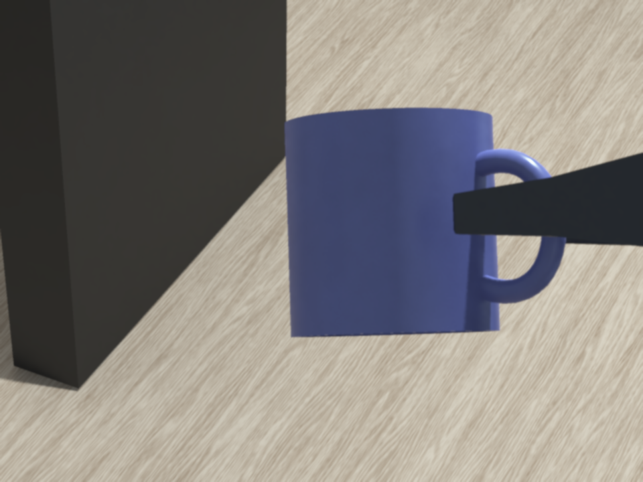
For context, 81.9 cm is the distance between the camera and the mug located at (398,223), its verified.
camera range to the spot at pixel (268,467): 199.1 cm
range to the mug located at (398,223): 81.9 cm
